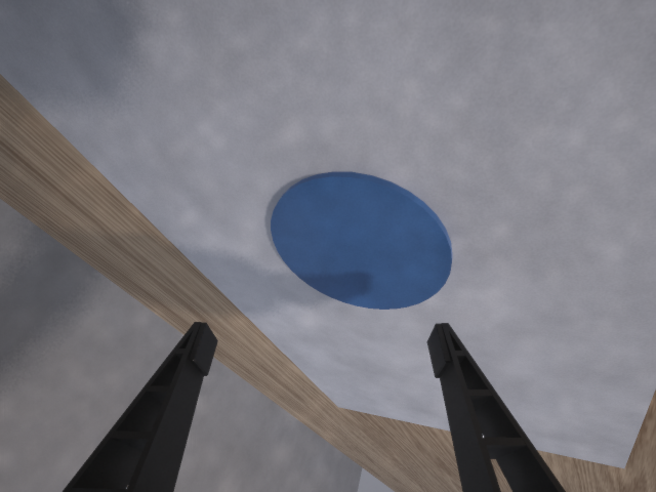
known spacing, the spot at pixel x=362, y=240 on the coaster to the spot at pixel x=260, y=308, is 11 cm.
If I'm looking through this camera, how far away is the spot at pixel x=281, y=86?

8.8 cm

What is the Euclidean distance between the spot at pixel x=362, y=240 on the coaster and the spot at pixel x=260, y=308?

11 cm

